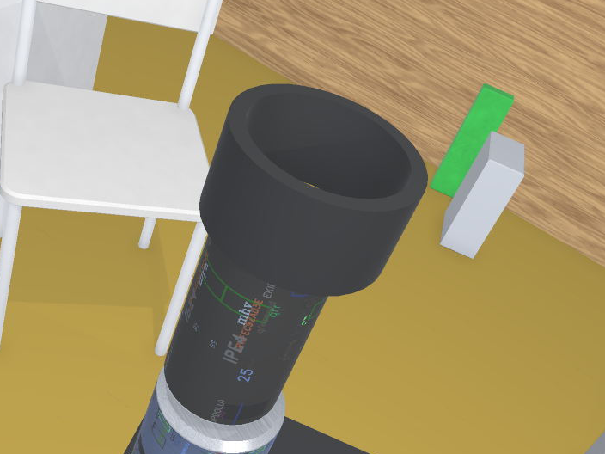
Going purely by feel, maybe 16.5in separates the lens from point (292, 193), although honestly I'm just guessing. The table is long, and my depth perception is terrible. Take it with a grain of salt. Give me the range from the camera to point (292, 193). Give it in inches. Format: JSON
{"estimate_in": 12}
